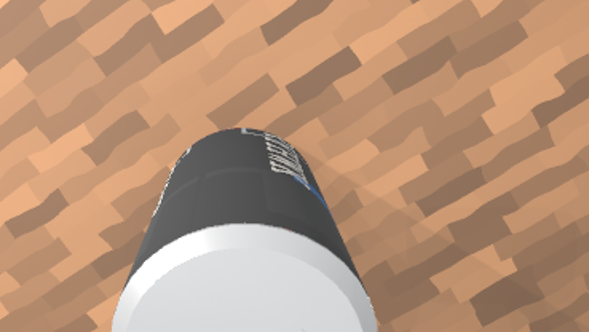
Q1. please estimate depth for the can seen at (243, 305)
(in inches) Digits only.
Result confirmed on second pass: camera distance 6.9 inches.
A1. 6.9

